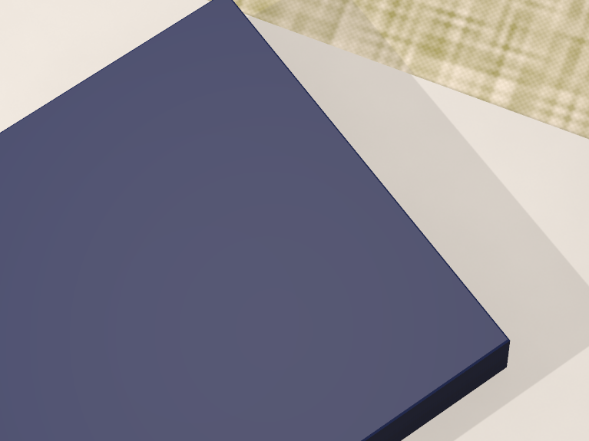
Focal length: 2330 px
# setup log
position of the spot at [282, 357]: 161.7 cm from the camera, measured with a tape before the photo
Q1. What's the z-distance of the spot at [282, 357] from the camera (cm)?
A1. 161.7

